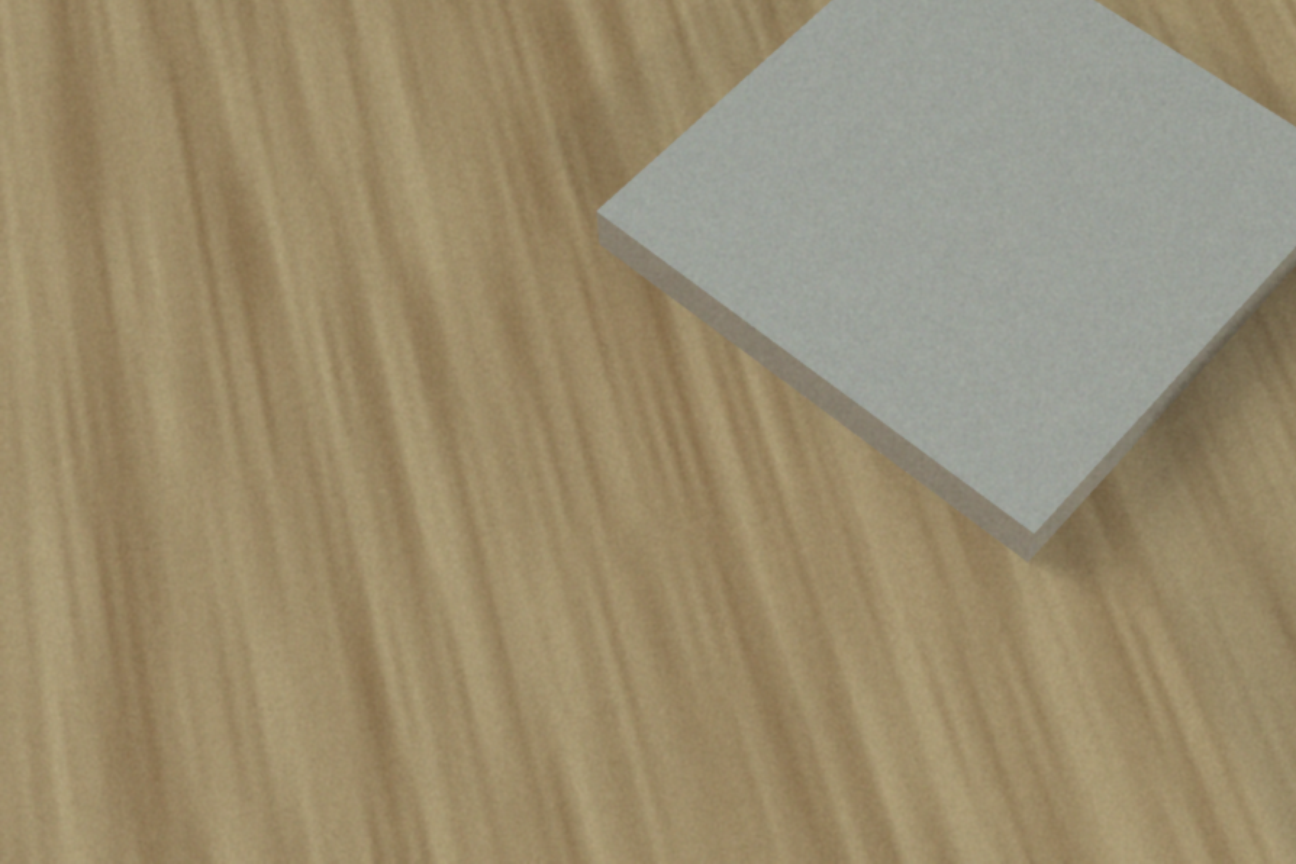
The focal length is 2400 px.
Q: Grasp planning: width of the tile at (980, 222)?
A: 8.1 cm
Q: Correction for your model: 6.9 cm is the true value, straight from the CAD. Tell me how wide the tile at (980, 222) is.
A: 6.9 cm
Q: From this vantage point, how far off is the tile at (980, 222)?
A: 29.6 cm
